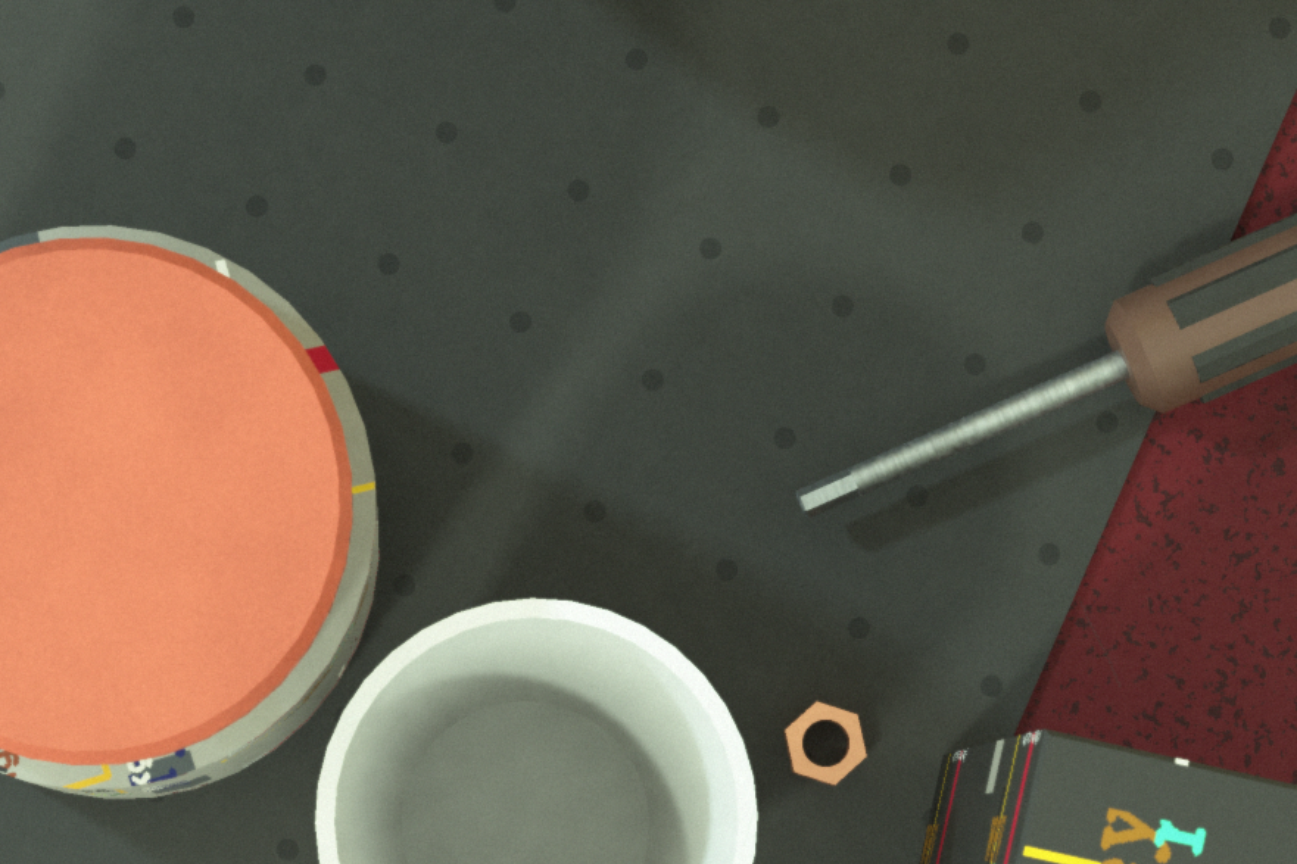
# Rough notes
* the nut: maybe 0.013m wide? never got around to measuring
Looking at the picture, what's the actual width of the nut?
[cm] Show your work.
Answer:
Depth ≈ 123.0 cm
Edge pixels: (787, 751), (862, 735)
Apparent size = √((862 - 787)² + (751 - 735)²) = 77 px
Focal length ≈ 7100 px
Physical size = depth × apparent size / focal length = 123.0 × 77 / 7100 = 1.3 cm
